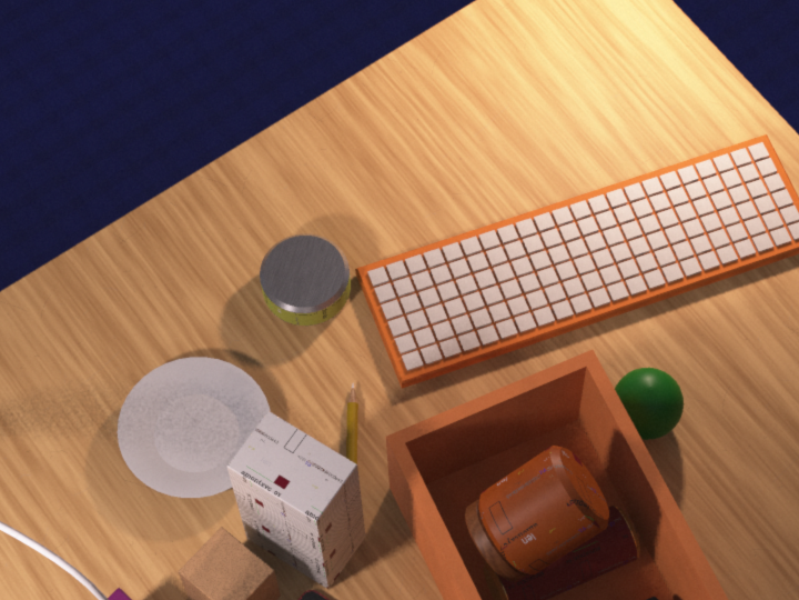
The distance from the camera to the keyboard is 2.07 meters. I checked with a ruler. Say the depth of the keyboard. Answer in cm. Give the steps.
Distance: about 207.0 cm, as given
So the depth is 207.0 cm.
